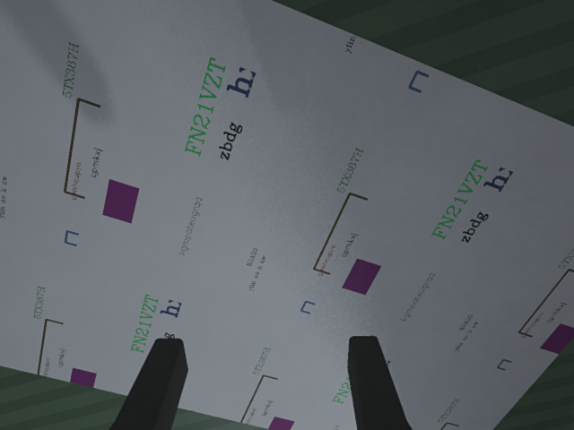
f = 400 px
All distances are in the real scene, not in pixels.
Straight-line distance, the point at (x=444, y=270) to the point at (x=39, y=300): 19.3 cm.
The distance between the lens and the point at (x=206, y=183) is 16.9 cm.
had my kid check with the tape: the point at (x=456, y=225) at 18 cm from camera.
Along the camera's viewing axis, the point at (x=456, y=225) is 18 cm out.
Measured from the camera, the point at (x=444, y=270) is 19.1 cm away.
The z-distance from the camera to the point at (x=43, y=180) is 16.8 cm.
